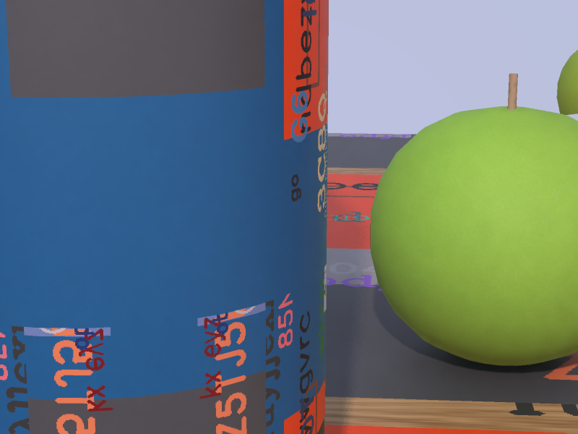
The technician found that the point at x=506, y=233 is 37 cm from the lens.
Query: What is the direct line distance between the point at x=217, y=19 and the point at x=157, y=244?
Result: I get 4.1 cm.
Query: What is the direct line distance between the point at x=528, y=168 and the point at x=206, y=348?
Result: 19.6 cm
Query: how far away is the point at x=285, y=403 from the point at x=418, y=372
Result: 19.3 cm
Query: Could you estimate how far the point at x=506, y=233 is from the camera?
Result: Depth: 37 cm.
